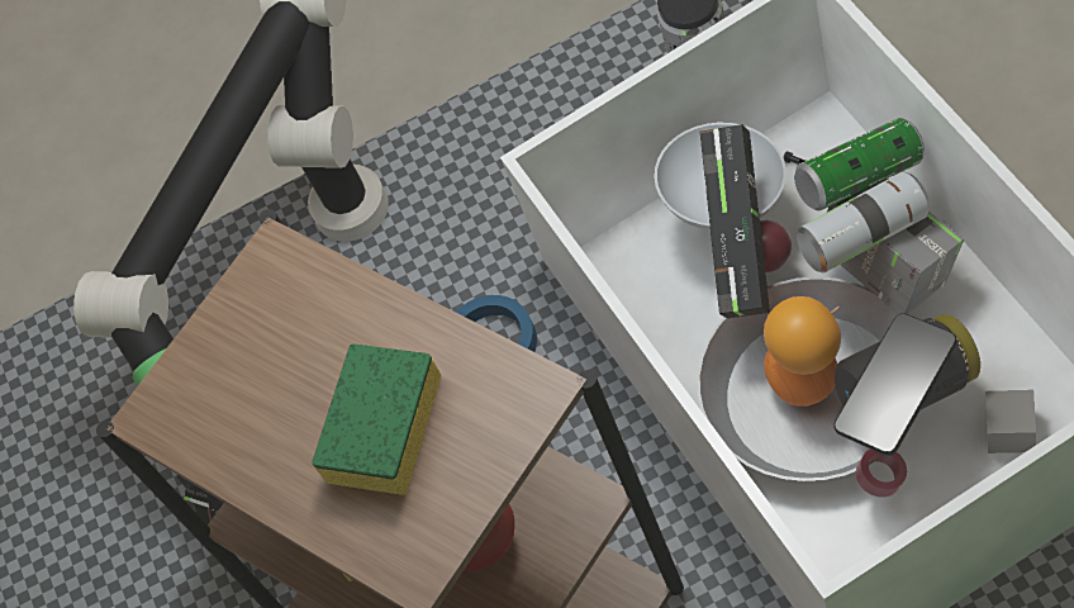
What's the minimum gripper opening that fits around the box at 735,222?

It measures about 0.05 m.

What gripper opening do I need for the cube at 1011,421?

It measures about 0.05 m.

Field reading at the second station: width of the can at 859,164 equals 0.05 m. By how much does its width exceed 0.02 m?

It works out to 0.03 m.

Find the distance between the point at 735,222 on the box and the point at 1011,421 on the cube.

0.35 m

